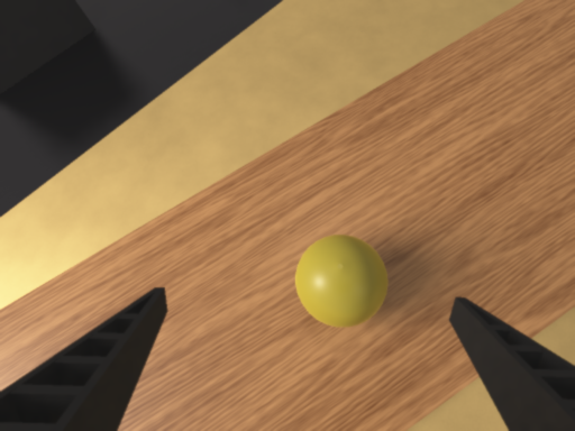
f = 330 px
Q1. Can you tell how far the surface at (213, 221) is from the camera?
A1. 274 mm

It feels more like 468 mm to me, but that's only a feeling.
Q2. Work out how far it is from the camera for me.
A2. 274 mm

